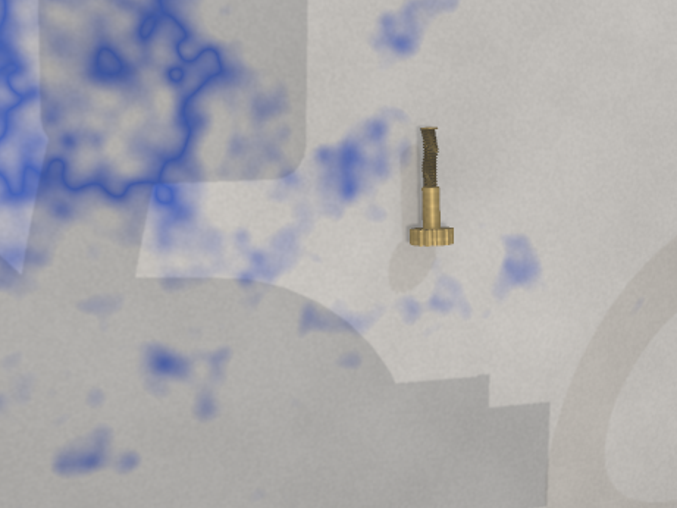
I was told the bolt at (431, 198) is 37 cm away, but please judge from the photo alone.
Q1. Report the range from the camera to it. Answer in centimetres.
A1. It's 13.2 cm away.

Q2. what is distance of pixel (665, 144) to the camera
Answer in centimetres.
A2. It's 14.7 cm away.

